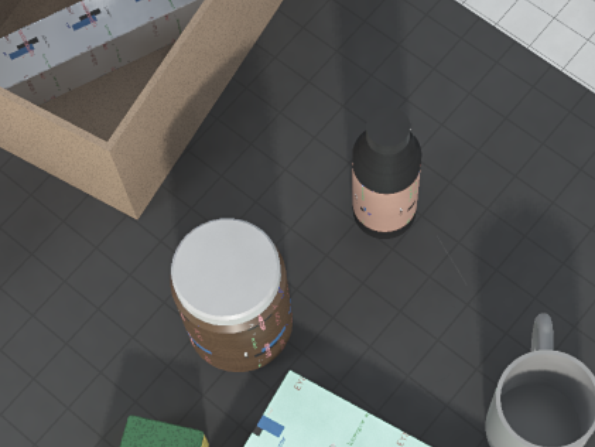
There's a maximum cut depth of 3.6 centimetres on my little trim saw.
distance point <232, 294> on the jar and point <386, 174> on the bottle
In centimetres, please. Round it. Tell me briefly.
Straight line: 14 centimetres.

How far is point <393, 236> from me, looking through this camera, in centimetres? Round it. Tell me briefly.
99 centimetres.

